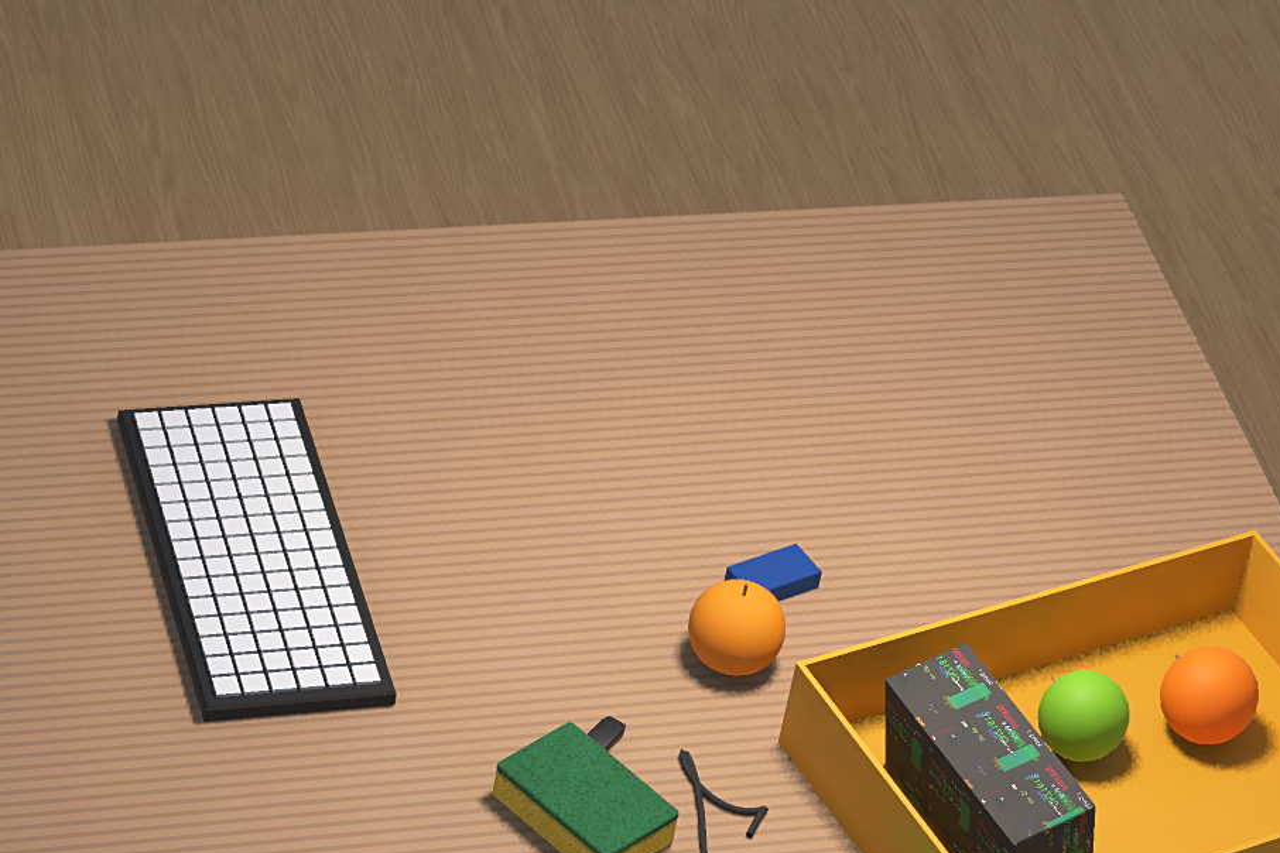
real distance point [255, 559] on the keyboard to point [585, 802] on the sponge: 0.3 metres
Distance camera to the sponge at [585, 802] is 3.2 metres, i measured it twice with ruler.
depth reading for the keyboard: 3.3 metres
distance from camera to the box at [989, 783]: 3.2 metres
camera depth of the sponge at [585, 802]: 3.2 metres
